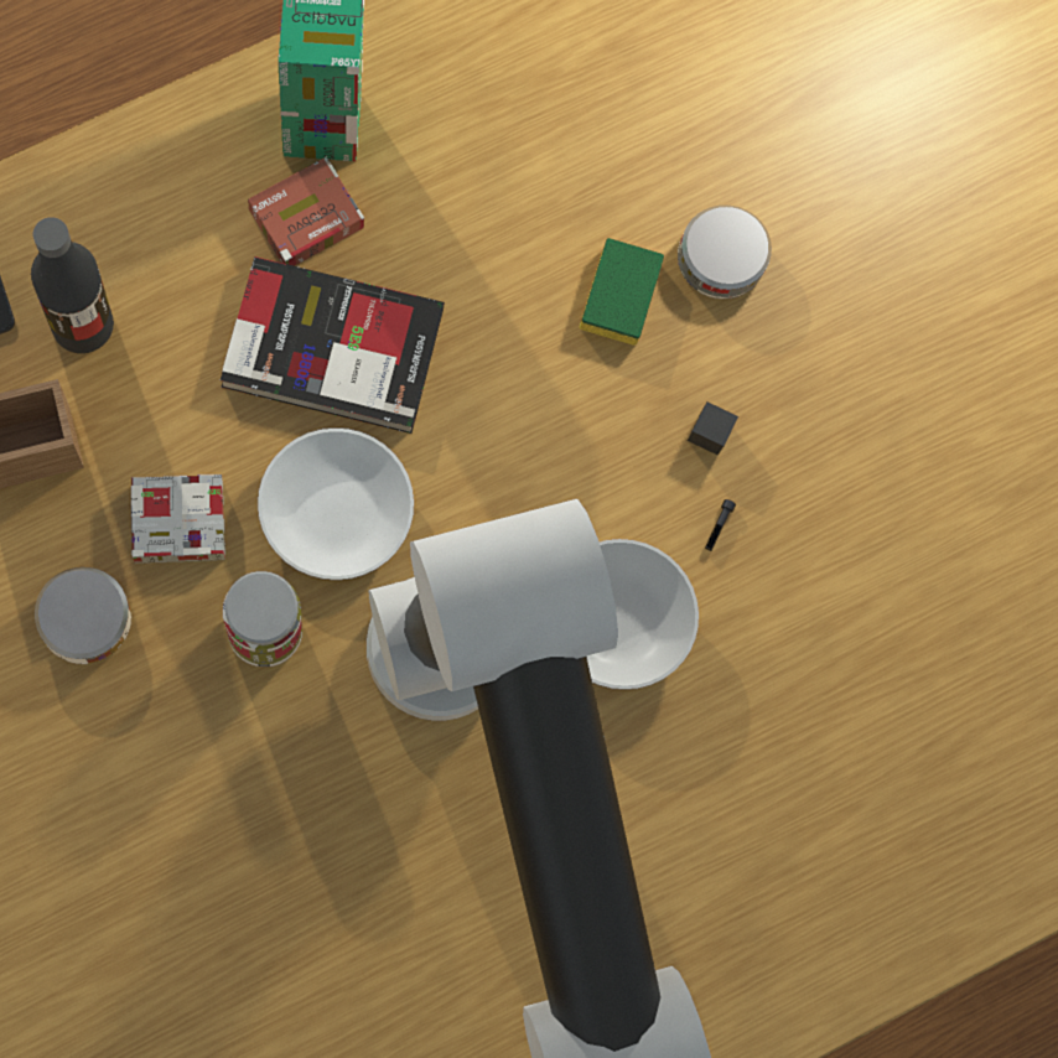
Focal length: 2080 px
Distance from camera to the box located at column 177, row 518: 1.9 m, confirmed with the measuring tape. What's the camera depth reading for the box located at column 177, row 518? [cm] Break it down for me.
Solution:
Distance ~ 190.0 cm (your figure)
So the depth is 190.0 cm.
